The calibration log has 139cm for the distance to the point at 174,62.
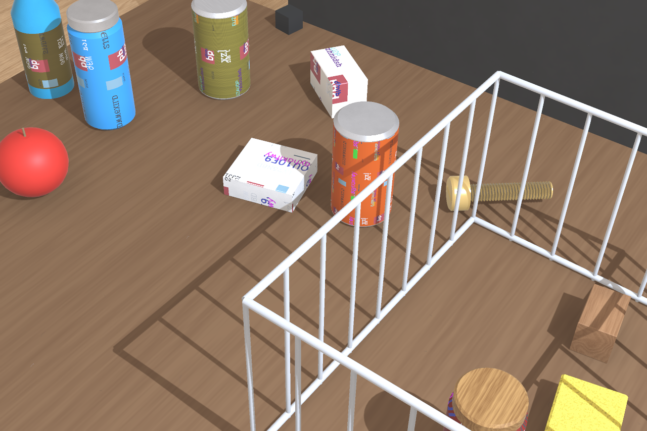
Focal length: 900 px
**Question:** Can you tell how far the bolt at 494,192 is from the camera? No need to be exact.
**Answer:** Approx. 113cm.

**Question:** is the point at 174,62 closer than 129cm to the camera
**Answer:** No.

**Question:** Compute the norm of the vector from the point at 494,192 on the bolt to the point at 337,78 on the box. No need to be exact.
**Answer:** Approx. 29cm.

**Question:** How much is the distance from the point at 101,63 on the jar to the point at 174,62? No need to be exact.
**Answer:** Approx. 22cm.

